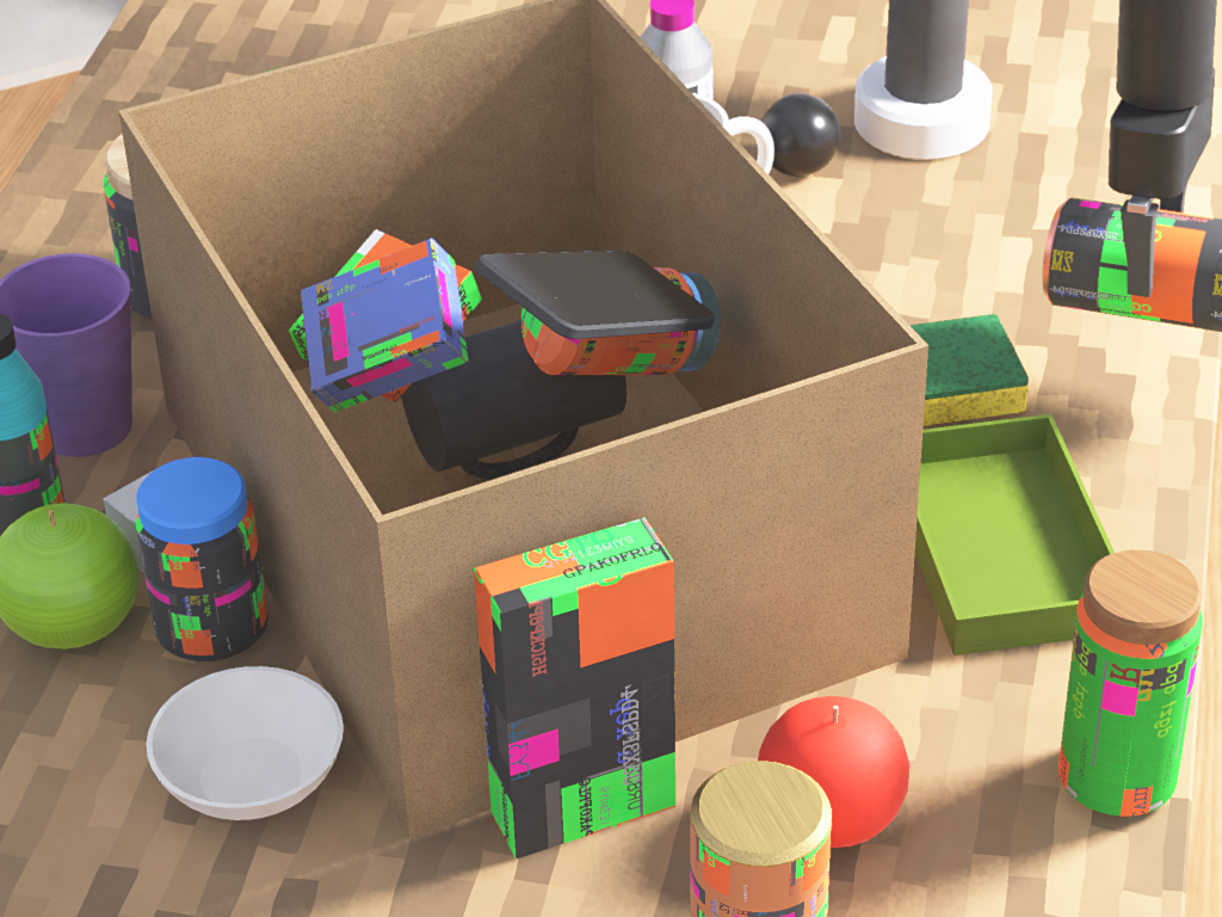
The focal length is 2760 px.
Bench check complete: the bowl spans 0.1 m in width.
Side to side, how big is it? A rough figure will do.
0.1 m.
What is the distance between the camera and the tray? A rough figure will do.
About 1.6 m.
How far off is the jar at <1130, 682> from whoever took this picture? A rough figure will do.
About 1.4 m.
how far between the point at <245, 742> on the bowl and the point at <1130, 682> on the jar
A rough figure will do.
About 0.5 m.
